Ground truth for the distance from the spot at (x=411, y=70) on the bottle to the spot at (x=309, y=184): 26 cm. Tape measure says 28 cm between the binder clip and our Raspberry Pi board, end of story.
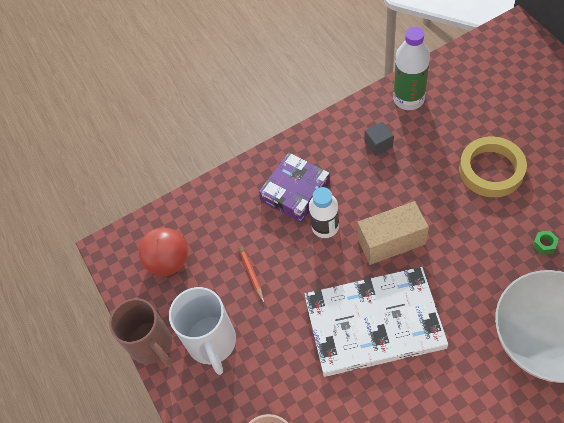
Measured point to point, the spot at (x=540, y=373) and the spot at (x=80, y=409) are 142 cm apart.
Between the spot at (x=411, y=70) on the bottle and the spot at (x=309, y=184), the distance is 26 cm.
